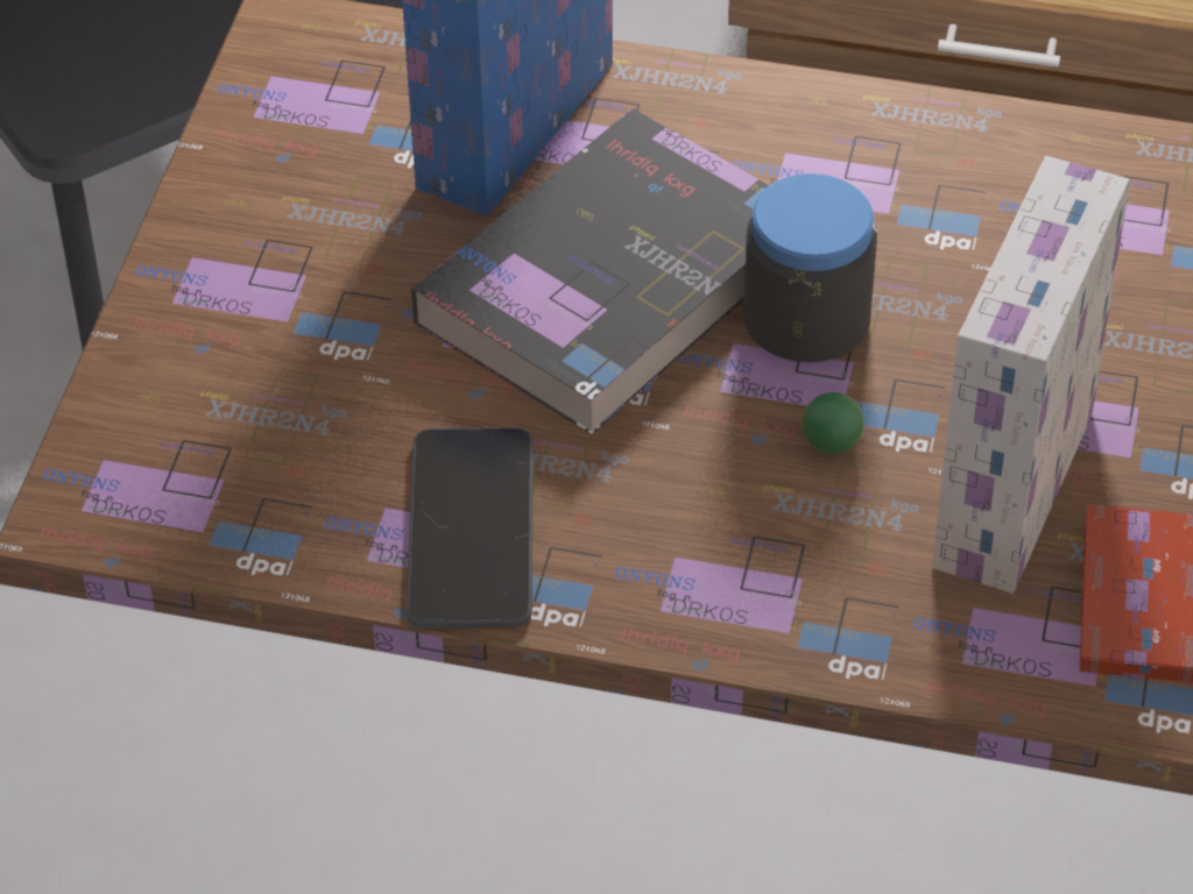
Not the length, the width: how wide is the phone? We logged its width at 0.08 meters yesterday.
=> 0.08 meters
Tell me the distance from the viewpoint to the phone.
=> 2.09 meters
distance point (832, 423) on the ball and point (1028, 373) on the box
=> 0.23 meters
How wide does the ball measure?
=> 0.04 meters
